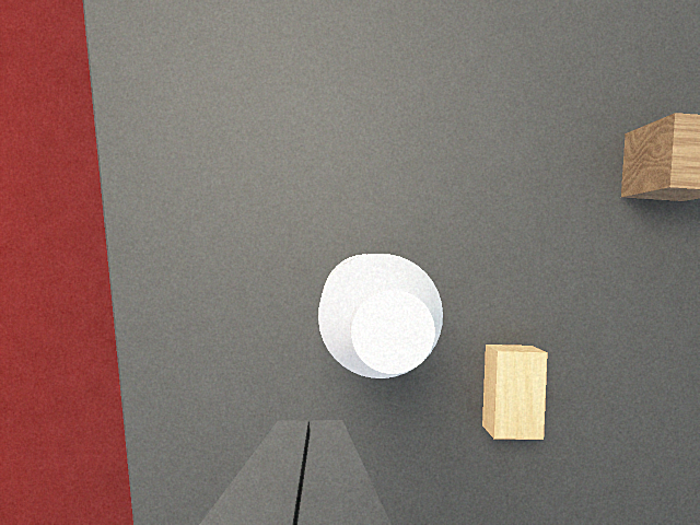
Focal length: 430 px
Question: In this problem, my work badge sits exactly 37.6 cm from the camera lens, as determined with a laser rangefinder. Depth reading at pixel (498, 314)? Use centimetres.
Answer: 29 cm

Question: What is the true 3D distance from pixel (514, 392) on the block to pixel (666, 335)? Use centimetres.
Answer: 12.1 cm

